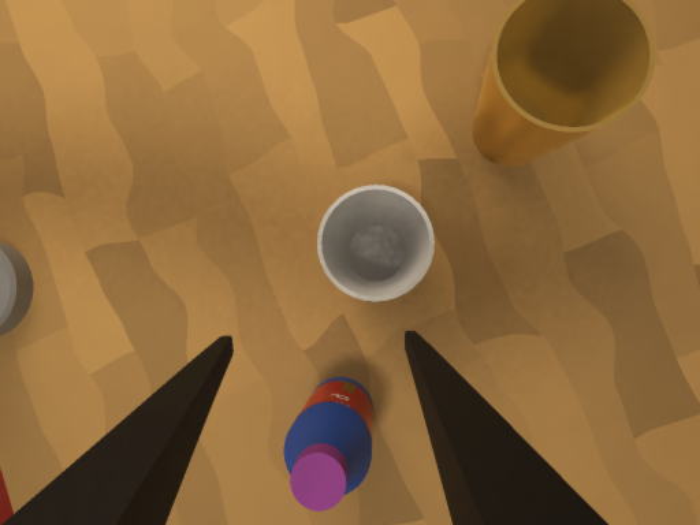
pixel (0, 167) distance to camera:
37.8 cm
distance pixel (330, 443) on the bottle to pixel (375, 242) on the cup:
16.8 cm
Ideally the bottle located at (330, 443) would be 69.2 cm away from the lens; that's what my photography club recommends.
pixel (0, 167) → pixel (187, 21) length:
22.2 cm
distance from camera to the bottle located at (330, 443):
23.1 cm
